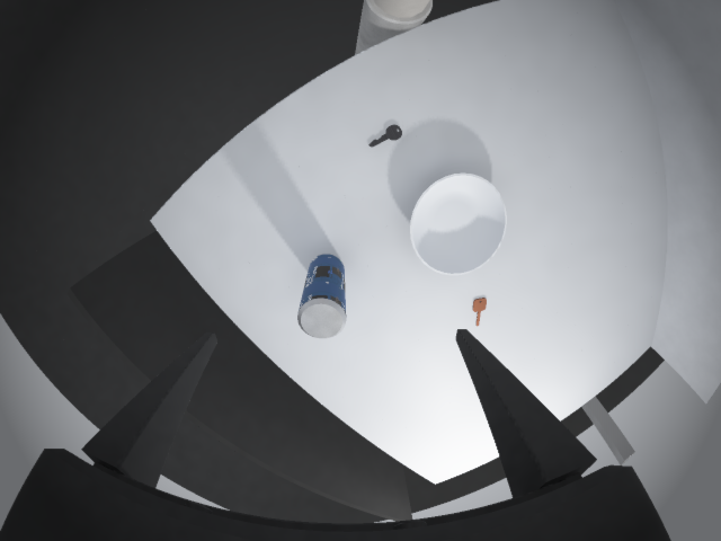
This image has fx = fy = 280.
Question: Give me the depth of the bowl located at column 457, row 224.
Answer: 39.5 cm

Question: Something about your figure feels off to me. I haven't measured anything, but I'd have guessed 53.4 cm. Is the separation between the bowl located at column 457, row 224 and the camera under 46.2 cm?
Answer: yes

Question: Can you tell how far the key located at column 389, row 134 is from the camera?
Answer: 33.6 cm

